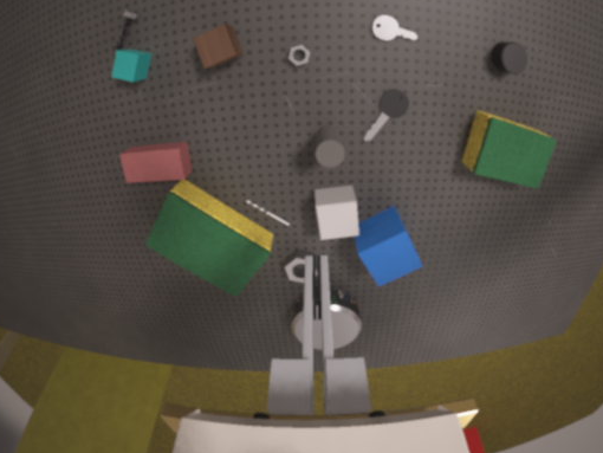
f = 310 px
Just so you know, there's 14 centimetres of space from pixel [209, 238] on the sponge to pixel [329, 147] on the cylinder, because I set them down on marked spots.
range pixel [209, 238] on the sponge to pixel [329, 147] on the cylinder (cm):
14
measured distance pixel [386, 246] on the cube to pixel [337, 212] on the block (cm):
5.3
